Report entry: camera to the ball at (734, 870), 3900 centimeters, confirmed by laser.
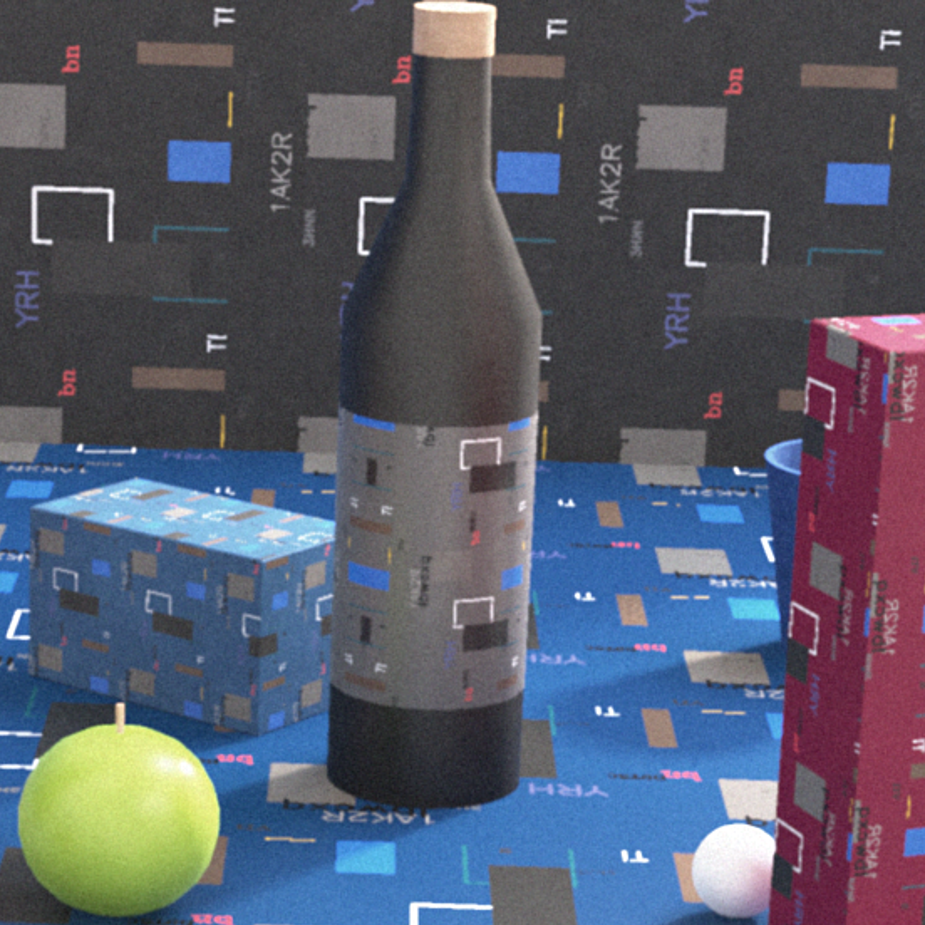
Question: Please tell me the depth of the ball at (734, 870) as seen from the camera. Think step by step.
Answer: 3900 centimeters can't be right, so I'll go by the picture.
Physical size ≈ 2.7 cm
Edges: (692, 868), (769, 873)
Size in the image = √((769 − 692)² + (873 − 868)²) = 77 px
Focal length ≈ 3510 px
Distance from the camera = focal length × physical size / size in the image = 3510 × 2.7 / 77 = 123.1 cm
